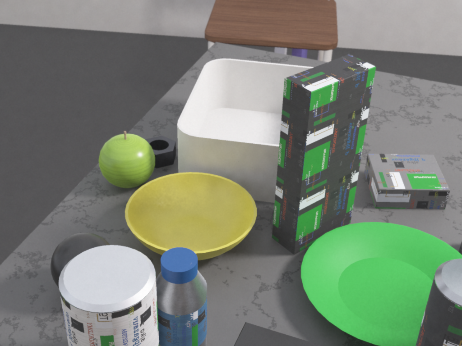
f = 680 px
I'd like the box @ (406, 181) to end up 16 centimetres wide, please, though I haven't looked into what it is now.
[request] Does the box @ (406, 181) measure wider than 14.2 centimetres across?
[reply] No.
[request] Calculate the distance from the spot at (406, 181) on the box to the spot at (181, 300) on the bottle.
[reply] 34.2 centimetres.
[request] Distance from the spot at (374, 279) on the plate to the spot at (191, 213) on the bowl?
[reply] 21.2 centimetres.
